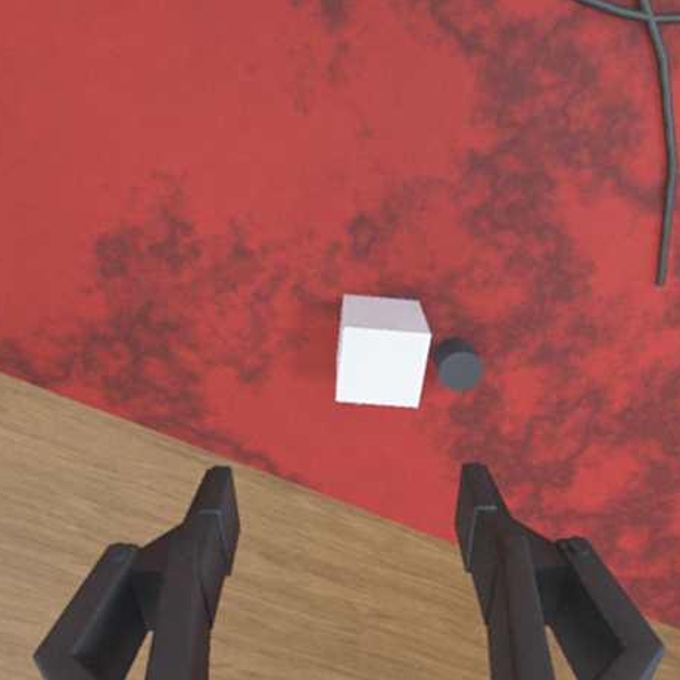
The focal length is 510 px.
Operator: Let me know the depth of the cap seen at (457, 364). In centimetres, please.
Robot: 34.8 centimeters.
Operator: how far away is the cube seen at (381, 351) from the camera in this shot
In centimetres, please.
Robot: 31 centimeters.
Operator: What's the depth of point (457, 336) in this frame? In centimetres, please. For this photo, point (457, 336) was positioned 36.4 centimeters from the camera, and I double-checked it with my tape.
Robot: 36.4 centimeters.
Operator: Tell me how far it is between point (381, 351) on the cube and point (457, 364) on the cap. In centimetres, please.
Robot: 6.7 centimeters.
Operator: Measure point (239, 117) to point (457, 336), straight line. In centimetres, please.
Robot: 20.5 centimeters.
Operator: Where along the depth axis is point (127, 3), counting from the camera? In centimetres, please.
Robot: 27.1 centimeters.
